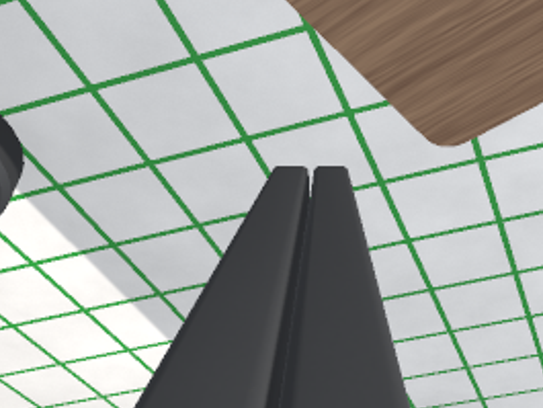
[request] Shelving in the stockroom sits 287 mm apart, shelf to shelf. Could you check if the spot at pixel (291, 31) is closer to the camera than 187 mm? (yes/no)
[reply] No
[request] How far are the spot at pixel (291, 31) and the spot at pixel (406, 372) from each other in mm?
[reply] 289 mm
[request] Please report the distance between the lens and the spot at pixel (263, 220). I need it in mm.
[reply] 104 mm
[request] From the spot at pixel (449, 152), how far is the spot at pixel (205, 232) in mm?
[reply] 135 mm
